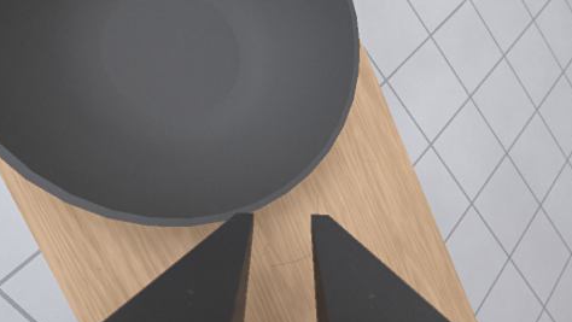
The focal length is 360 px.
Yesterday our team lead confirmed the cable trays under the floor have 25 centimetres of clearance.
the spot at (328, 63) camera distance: 18 centimetres.
